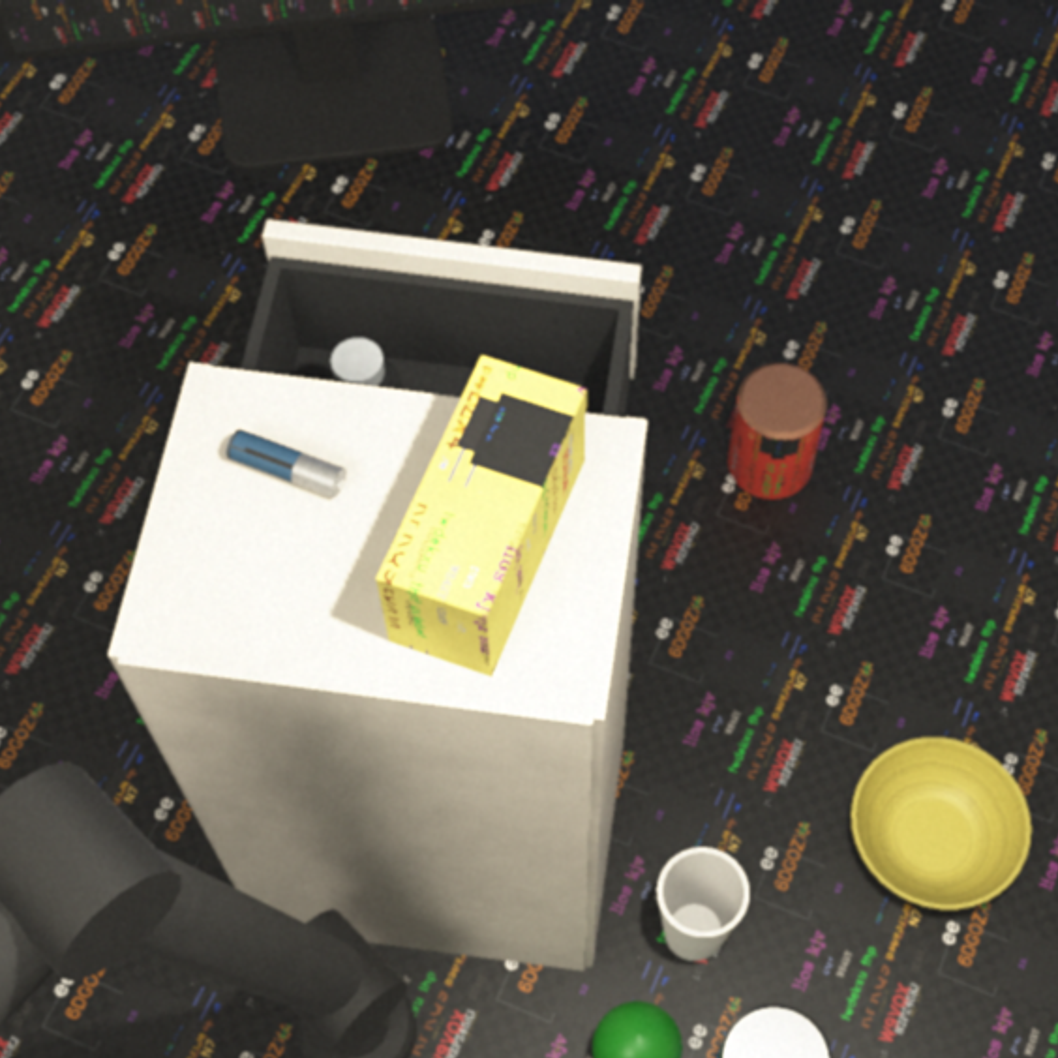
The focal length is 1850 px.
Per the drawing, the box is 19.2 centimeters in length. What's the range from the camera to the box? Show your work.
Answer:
True size = 19.2 cm (your figure)
Edges: (422, 654), (541, 376)
Apparent size = √((541 − 422)² + (654 − 376)²) = 302 px
Distance from the camera = focal length × true size / apparent size = 1850 × 19.2 / 302 = 117.6 cm
